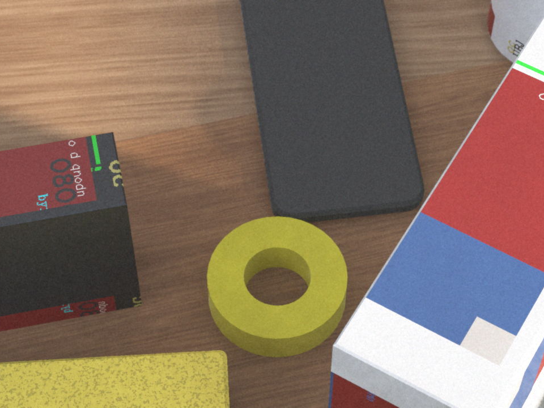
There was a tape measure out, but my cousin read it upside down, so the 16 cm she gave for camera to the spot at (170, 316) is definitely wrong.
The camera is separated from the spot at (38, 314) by 72 cm.
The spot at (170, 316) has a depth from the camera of 73.2 cm.
